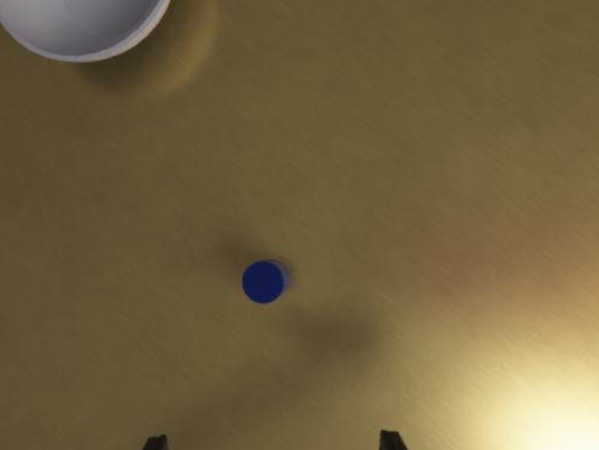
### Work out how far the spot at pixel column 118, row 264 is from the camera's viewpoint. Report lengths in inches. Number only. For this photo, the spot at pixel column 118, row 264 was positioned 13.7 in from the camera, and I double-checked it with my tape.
13.7

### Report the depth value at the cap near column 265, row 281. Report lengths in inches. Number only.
12

